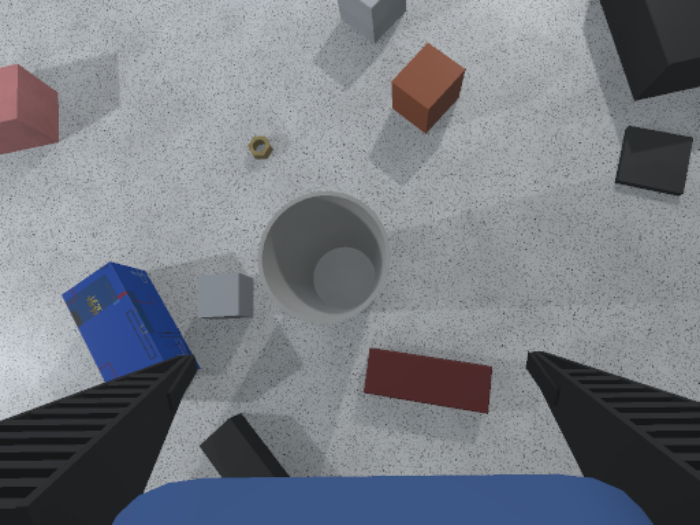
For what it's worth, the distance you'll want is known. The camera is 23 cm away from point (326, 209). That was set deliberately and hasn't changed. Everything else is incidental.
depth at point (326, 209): 23 cm
